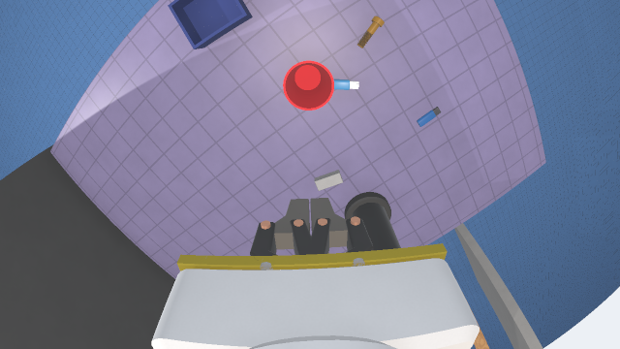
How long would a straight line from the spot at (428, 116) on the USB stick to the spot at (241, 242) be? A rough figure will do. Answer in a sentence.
The distance is about 44 centimetres.
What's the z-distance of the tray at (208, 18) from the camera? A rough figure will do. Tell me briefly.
Depth: 38 centimetres.
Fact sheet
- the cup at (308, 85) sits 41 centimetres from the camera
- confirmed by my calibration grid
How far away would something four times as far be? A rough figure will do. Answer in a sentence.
Going by the figure you gave, it's 164 centimetres.
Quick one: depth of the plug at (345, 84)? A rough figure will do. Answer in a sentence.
That's 40 centimetres.
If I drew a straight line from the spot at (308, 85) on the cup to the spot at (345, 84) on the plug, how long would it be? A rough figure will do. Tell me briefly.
5 centimetres
